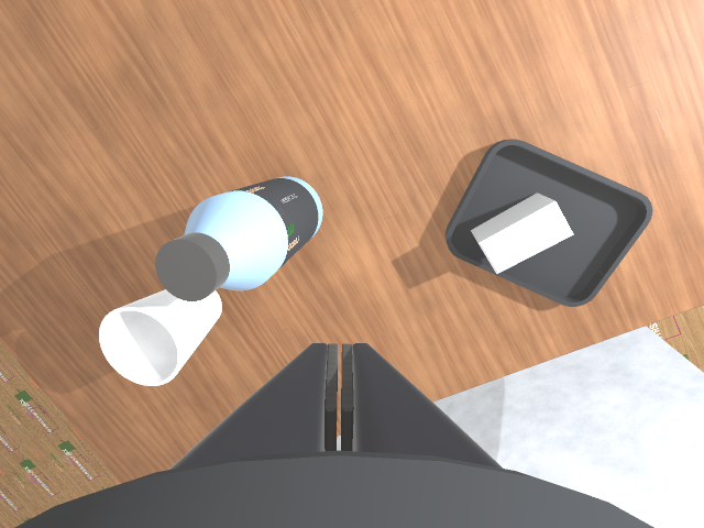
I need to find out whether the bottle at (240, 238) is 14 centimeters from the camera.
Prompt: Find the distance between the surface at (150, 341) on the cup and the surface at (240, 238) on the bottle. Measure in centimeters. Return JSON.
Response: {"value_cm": 19}

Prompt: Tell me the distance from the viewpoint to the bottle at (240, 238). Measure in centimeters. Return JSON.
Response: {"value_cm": 18.9}

